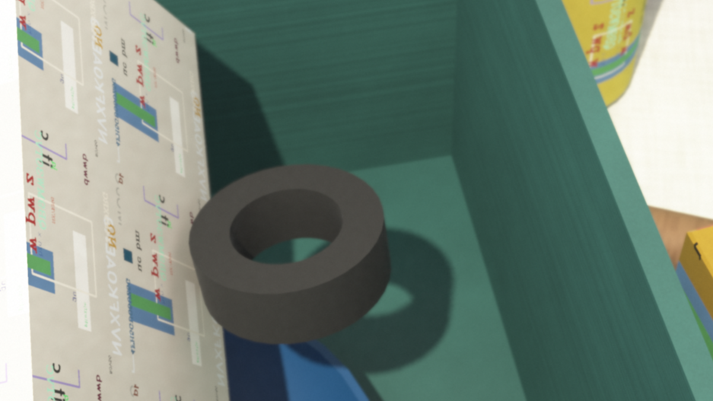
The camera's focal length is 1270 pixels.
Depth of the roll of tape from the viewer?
0.334m

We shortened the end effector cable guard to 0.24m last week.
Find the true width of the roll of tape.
0.053m

